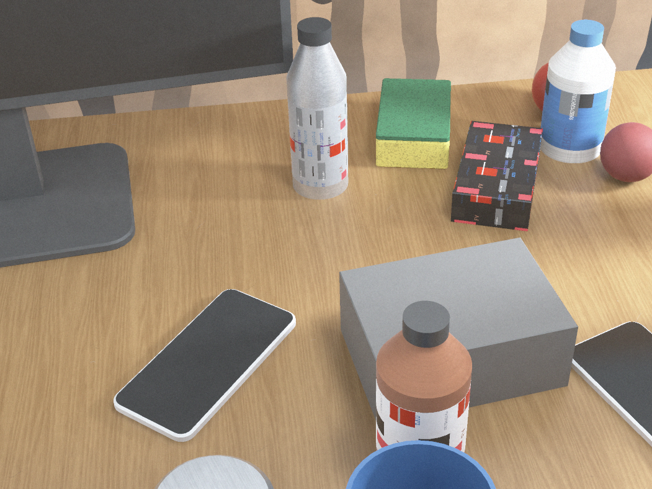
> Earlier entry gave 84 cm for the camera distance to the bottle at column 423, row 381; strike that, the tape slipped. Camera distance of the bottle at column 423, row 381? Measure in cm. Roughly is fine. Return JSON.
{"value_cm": 65}
